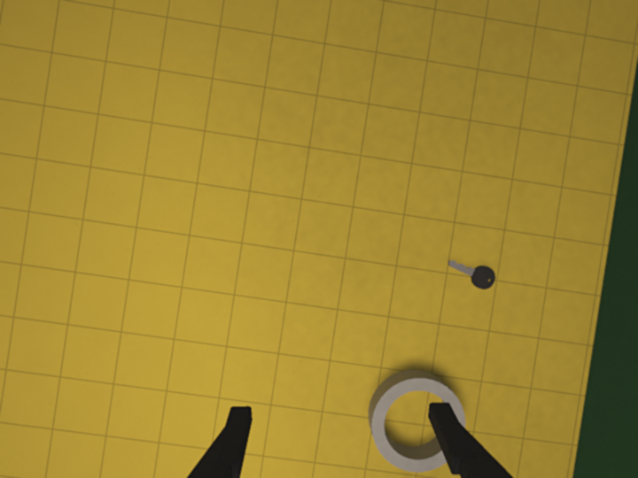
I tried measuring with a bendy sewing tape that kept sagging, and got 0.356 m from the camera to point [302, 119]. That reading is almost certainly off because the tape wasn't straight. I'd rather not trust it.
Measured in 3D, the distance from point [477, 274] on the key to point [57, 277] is 0.474 m.
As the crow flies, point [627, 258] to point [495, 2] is 0.625 m.
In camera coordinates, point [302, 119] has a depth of 0.401 m.
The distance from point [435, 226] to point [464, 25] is 0.233 m.
